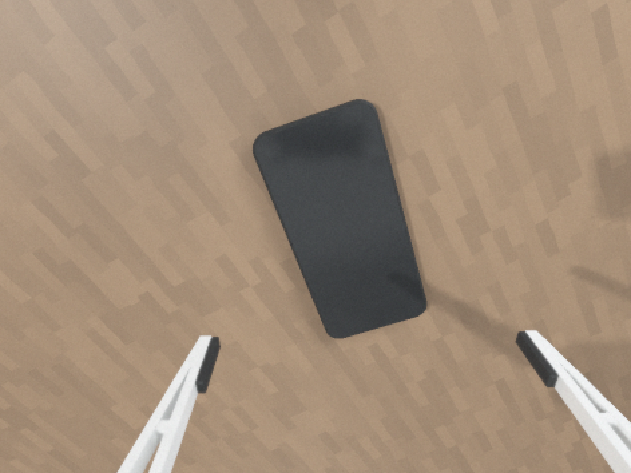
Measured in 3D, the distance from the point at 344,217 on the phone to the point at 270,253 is 5.3 centimetres.
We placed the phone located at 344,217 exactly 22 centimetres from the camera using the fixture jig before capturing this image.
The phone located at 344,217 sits 22 centimetres from the camera.
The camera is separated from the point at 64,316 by 25.3 centimetres.
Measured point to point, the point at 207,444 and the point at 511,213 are 28.9 centimetres apart.
